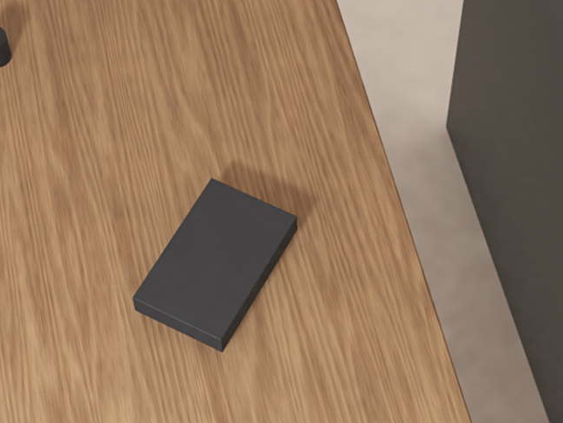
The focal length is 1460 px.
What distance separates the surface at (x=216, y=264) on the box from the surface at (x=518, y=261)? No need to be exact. Close to 1 m.
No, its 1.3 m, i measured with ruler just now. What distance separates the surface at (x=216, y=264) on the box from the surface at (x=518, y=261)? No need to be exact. The answer is 1.3 m.
